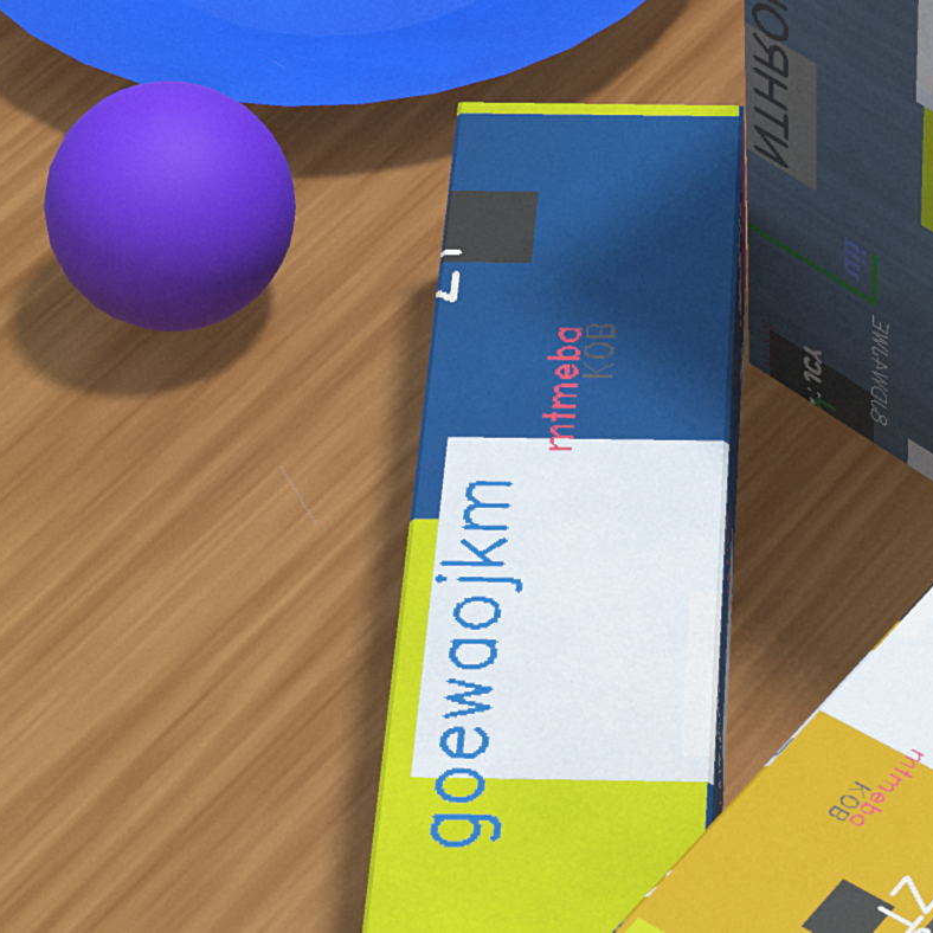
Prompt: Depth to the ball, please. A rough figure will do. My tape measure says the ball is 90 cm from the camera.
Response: 90 cm.

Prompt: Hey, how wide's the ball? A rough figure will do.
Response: 5 cm.

